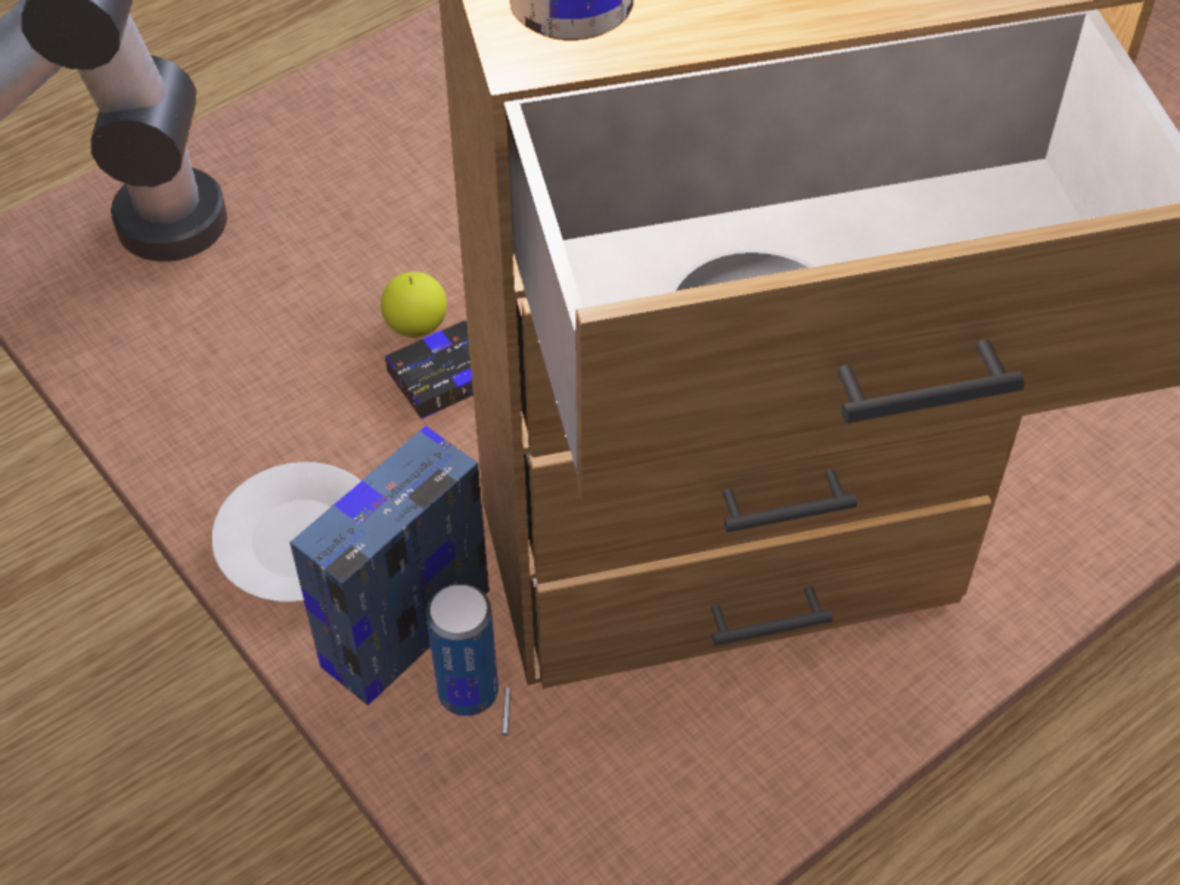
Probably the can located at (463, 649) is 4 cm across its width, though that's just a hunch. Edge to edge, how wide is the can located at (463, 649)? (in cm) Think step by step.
Distance from the camera ≈ 139.0 cm
Opposite edges: (431, 653), (494, 647)
Span in pixels = √((494 - 431)² + (653 - 647)²) = 63 px
Focal length ≈ 1700 px
Physical span = distance from the camera · span in pixels / focal length = 139.0 · 63 / 1700 = 5.2 cm
